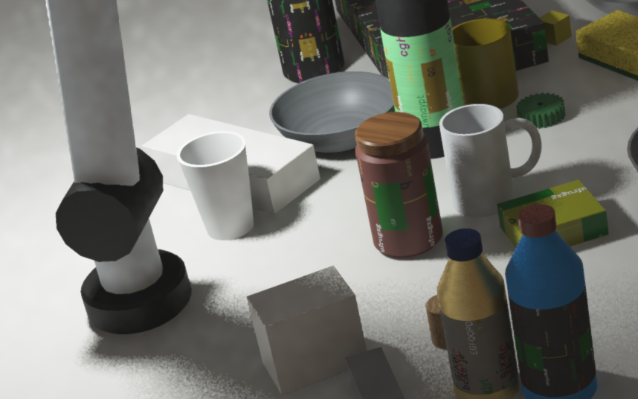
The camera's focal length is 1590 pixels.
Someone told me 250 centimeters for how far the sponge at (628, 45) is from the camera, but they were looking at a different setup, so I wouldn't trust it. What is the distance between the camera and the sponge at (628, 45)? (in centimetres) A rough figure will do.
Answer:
181
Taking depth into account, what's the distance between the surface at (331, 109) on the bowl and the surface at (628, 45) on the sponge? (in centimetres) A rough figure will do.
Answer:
35
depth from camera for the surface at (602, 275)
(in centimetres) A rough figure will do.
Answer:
150
